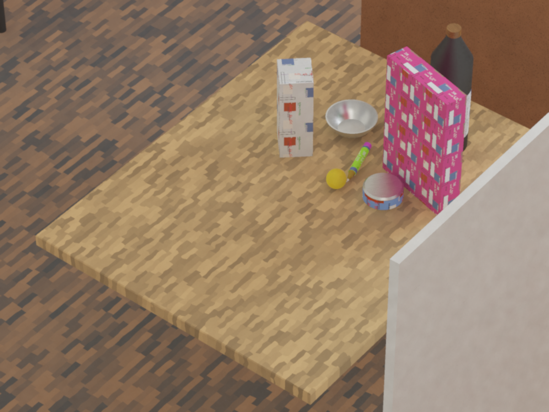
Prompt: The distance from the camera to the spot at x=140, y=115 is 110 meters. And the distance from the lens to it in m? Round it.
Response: About 5.9 meters, going by the photo. Is 110 meters a typo?

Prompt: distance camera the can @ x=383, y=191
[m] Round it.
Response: about 4.7 meters

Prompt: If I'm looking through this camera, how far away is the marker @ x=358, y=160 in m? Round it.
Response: about 4.8 meters

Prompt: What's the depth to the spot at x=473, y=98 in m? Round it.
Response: about 5.3 meters

